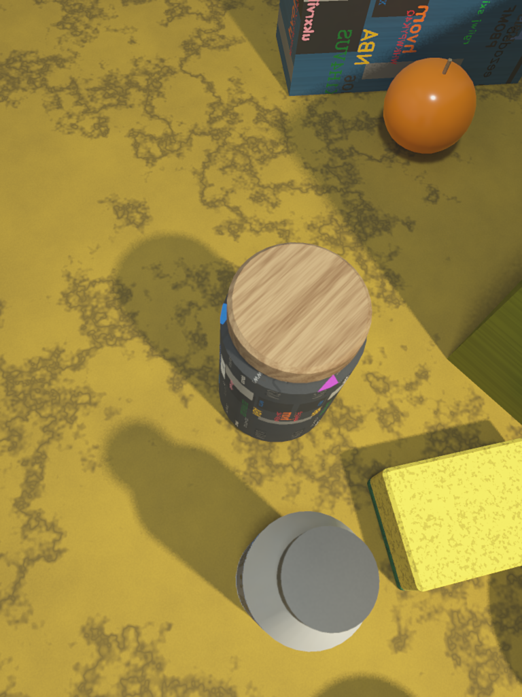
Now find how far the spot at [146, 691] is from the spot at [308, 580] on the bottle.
15.6 cm
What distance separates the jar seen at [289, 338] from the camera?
22.3 cm
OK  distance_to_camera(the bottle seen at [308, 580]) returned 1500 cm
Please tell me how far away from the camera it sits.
Roughly 17.1 cm. The 1500 cm figure must have the wrong number or unit.
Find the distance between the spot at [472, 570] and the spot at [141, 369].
20.4 cm
